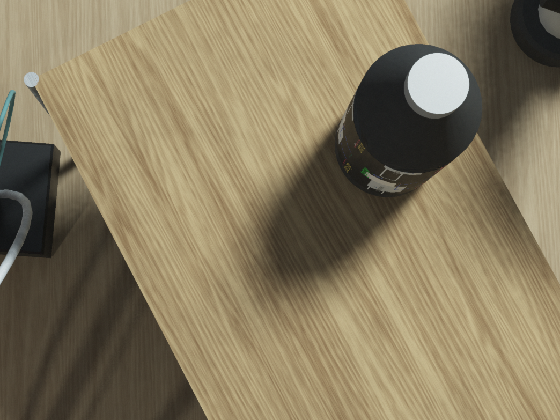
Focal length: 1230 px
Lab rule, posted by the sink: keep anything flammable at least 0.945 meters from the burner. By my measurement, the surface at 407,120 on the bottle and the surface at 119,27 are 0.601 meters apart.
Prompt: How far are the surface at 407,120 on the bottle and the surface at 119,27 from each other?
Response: 0.601 meters

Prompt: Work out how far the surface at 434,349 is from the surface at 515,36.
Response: 0.481 meters

